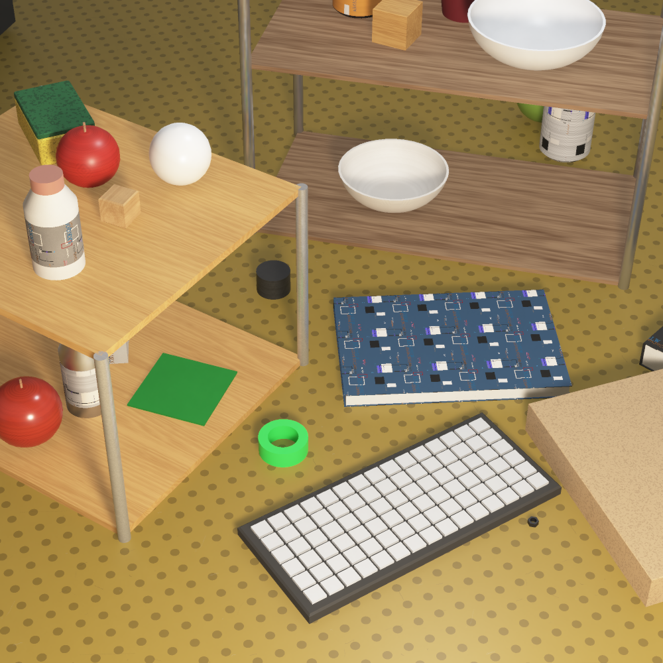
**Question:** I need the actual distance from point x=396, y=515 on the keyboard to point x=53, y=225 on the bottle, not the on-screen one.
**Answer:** ~1.4 feet.

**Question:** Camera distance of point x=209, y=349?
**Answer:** ~5.2 feet.

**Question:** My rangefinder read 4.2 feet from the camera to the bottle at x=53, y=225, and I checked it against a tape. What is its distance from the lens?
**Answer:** 4.2 feet.

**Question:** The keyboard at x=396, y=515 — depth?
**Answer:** ~4.6 feet.

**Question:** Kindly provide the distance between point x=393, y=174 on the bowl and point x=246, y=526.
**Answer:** ~2.1 feet.

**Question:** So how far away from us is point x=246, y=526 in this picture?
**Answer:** ~4.5 feet.

